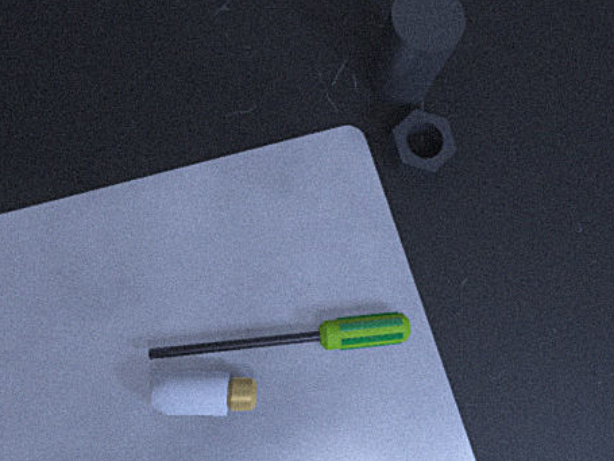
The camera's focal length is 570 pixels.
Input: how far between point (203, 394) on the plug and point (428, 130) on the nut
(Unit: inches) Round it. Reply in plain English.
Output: A straight line from point (203, 394) on the plug to point (428, 130) on the nut would be 7 inches long.
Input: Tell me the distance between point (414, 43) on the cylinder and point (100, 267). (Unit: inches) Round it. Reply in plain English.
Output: The segment joining point (414, 43) on the cylinder and point (100, 267) has a length of 8 inches.
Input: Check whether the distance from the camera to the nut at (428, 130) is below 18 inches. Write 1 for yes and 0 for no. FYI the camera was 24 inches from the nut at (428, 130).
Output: 0
